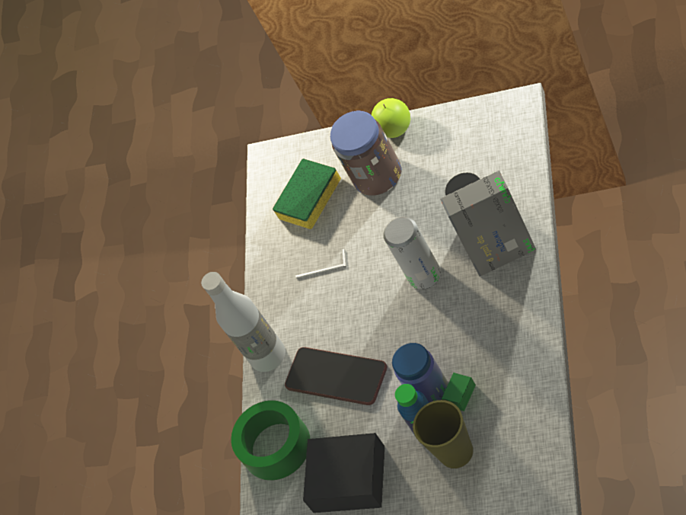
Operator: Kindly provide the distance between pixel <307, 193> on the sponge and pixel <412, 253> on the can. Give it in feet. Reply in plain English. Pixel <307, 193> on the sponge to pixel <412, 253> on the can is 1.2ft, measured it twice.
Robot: As the crow flies, pixel <307, 193> on the sponge to pixel <412, 253> on the can is 1.2ft.
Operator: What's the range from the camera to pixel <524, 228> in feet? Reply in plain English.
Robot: The depth of pixel <524, 228> is 11.4ft.
